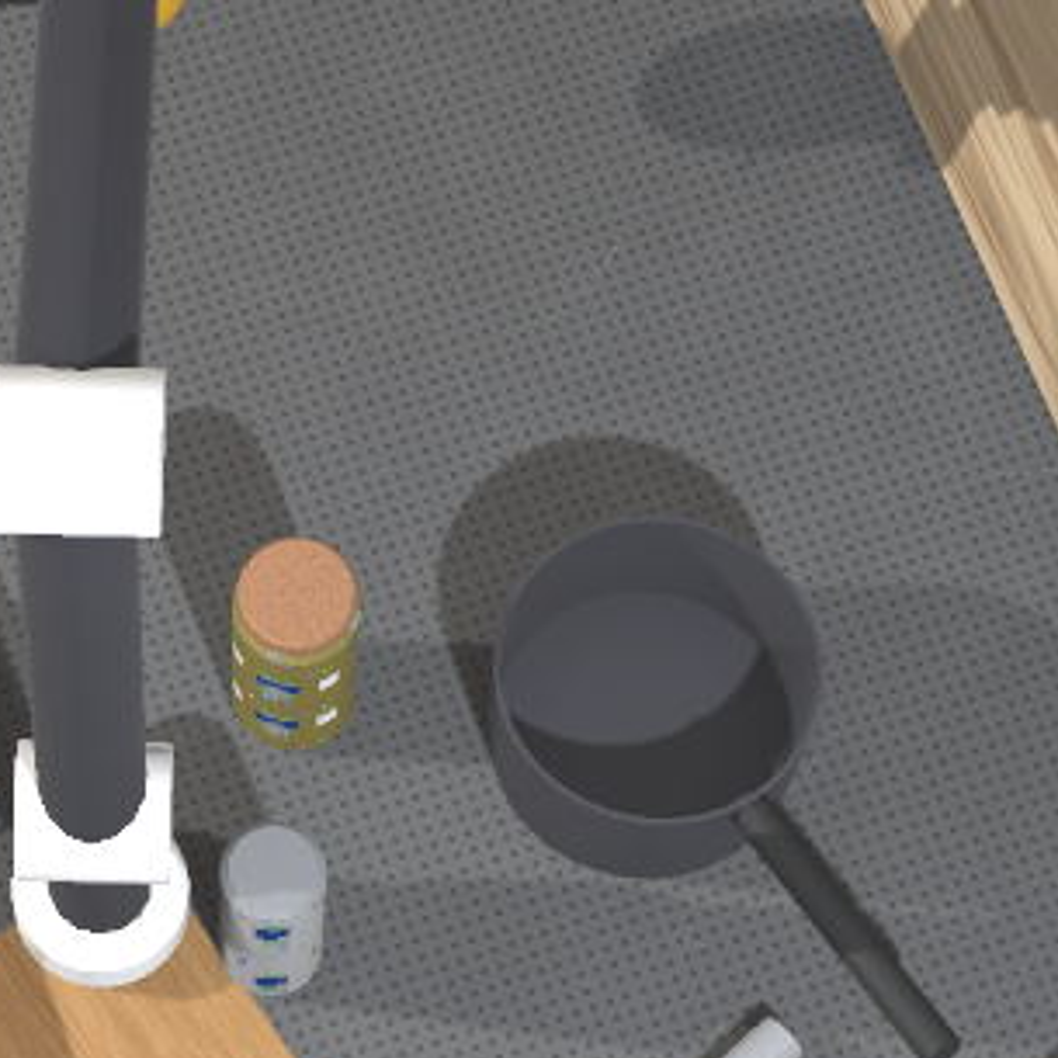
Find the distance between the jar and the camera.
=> Approx. 7.4ft
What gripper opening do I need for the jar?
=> Approx. 0.2ft
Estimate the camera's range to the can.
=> Approx. 7.3ft
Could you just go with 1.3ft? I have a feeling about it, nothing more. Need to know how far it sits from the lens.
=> Approx. 7.3ft
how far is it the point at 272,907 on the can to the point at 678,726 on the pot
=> Approx. 1ft
